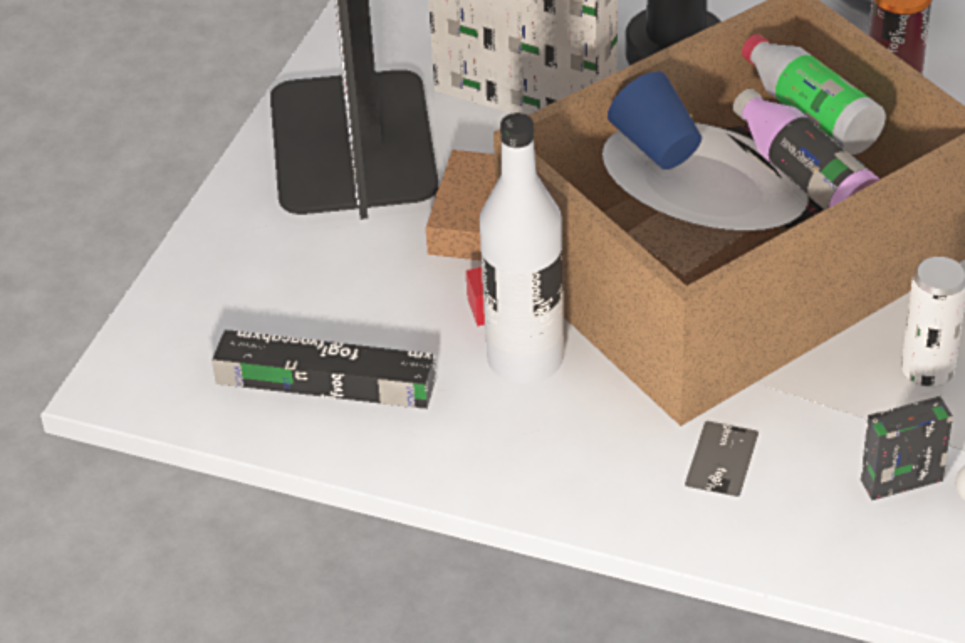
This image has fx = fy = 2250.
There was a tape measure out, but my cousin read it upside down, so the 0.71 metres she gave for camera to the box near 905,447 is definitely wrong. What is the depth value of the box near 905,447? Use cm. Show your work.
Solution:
True size ≈ 8.2 cm
Edges: (862, 459), (948, 437)
Size in the image = √((948 − 862)² + (459 − 437)²) = 89 px
Depth = focal length × true size / size in the image = 2250 × 8.2 / 89 = 207.3 cm
